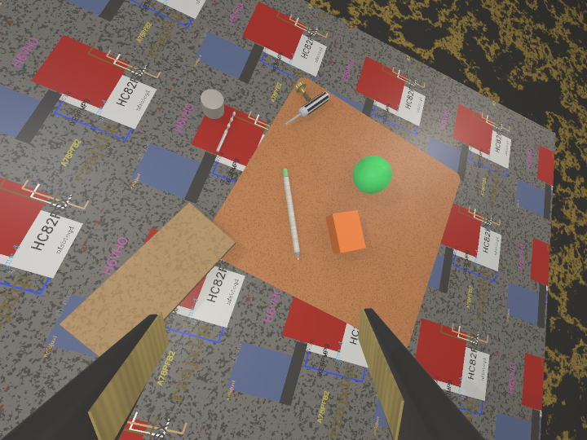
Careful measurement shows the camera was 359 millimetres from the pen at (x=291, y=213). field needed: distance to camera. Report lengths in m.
0.359 m from the camera.

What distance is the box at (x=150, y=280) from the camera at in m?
Depth: 0.29 m.

